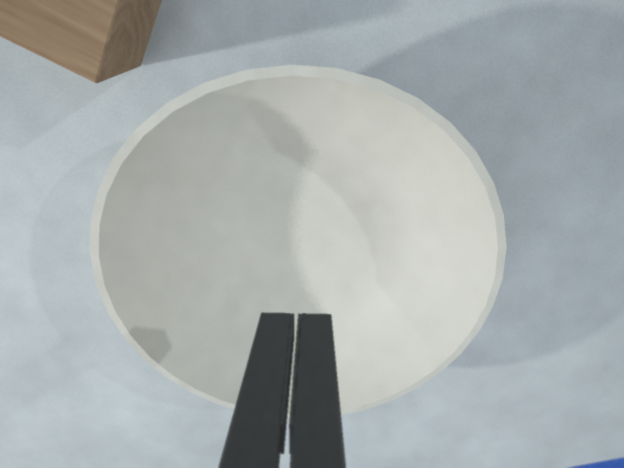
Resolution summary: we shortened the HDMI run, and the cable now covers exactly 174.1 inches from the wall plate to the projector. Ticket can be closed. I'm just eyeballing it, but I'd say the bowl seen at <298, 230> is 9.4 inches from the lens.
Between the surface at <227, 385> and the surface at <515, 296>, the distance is 5.6 inches.
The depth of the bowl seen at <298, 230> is 7.3 inches.
